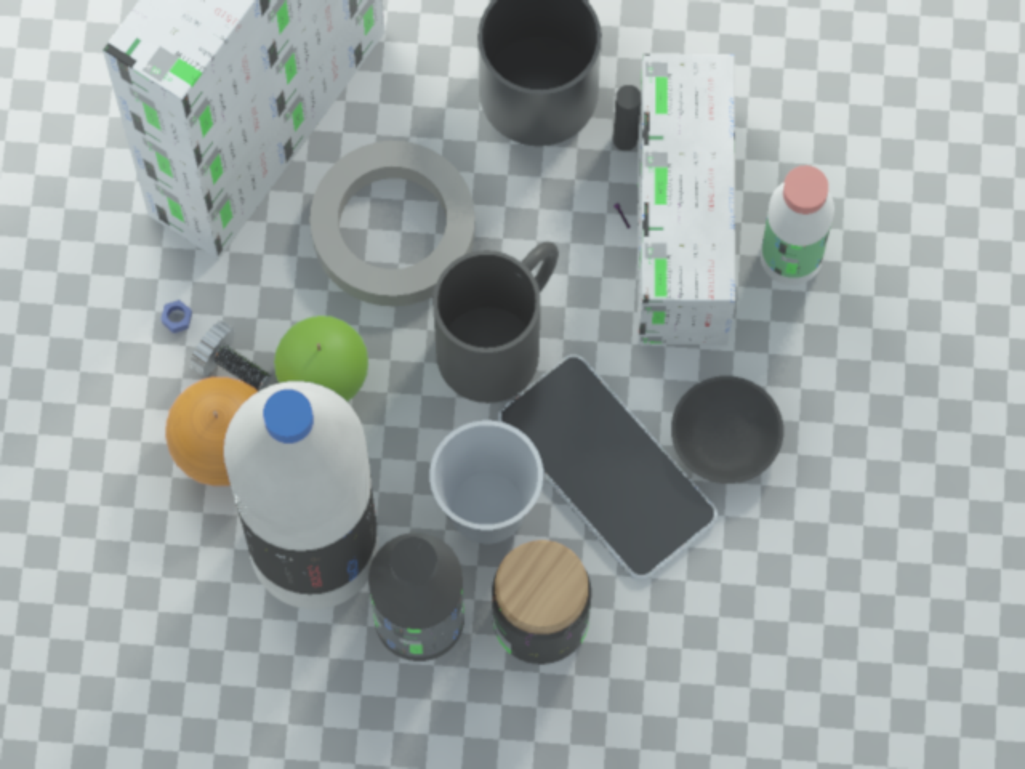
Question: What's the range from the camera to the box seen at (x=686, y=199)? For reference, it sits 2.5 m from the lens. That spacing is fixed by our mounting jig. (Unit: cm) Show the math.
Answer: Distance = 250.0 cm (given)
There's nothing to calculate: the depth is 250.0 cm.
